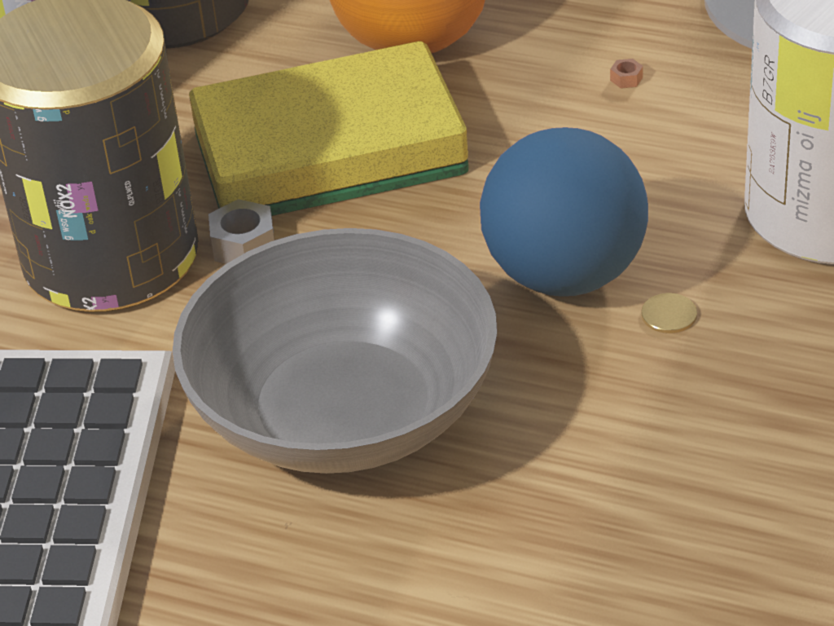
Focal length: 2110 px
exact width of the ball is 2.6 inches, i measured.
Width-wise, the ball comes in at 2.6 inches.
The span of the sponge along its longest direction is 4.4 inches.
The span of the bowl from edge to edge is 4.7 inches.
